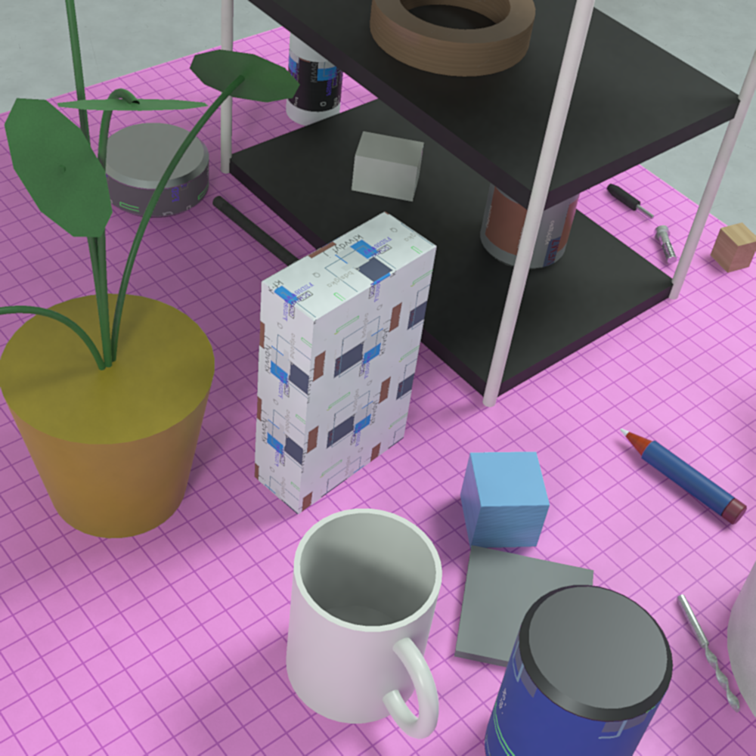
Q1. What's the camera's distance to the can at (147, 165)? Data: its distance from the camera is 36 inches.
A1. 36 inches

